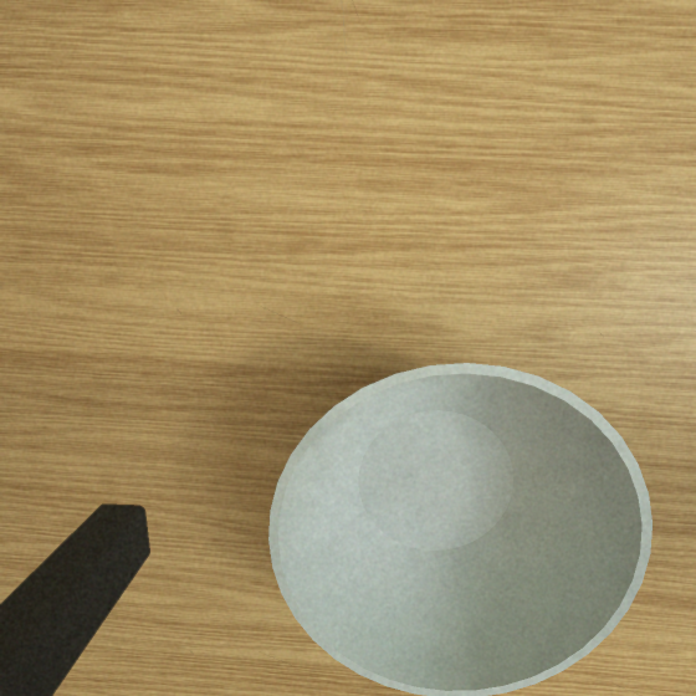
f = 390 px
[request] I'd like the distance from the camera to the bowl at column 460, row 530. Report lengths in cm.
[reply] about 15.9 cm
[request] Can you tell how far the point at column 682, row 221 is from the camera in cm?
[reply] about 13.6 cm
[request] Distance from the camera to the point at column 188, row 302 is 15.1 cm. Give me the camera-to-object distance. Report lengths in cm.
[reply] 15.1 cm
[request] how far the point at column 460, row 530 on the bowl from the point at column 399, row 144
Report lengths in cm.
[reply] about 15 cm
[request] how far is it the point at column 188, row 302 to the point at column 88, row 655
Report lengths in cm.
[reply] about 18.1 cm
